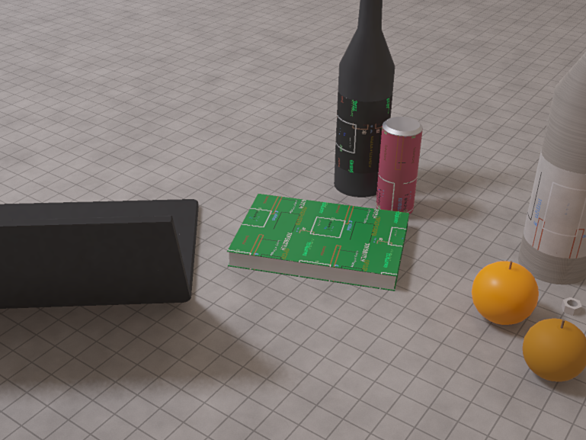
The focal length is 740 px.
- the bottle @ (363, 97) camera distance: 997 mm
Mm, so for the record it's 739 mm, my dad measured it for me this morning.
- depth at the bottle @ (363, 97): 739 mm
